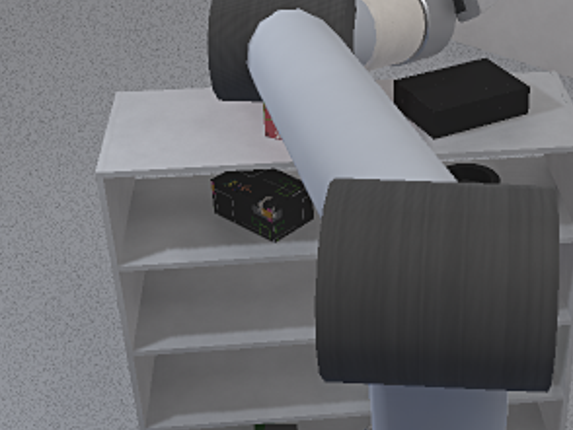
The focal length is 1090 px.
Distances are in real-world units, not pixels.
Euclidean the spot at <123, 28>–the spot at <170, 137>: 242 cm
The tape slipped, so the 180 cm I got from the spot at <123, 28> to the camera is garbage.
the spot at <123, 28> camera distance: 388 cm
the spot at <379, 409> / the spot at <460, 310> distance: 10 cm
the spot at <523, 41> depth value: 345 cm
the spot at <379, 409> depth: 49 cm
